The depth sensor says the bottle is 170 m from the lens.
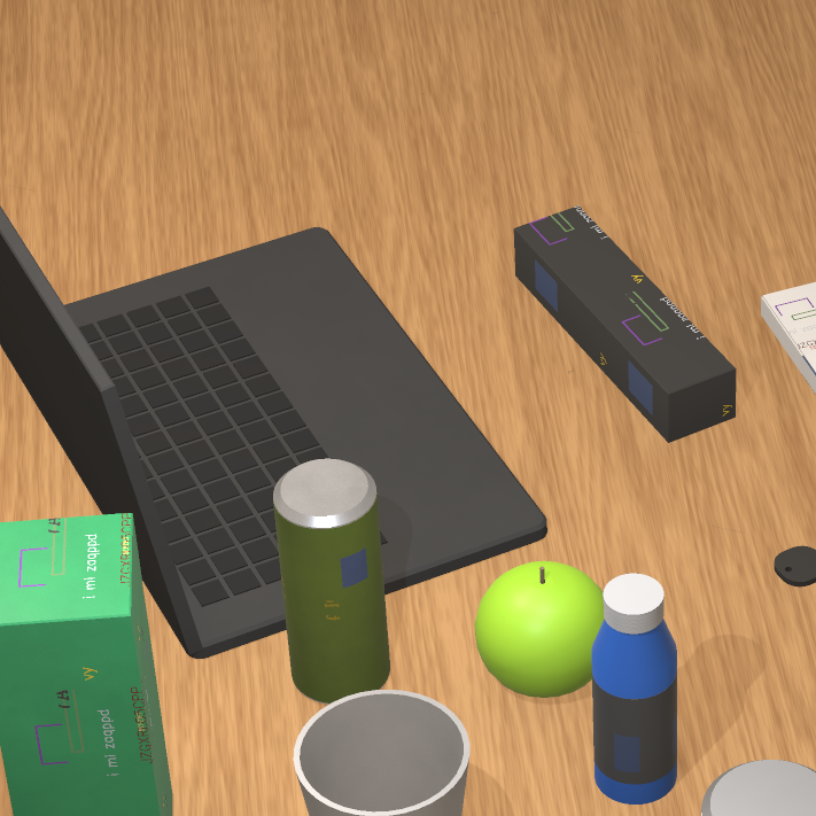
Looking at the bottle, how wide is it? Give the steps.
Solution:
170 m can't be right, so I'll go by the picture.
Distance ≈ 167.0 cm
Edge pixels: (592, 689), (676, 689)
Apparent size = 676 - 592 = 84 px
Focal length ≈ 3340 px
True size = distance × apparent size / focal length = 167.0 × 84 / 3340 = 4.2 cm
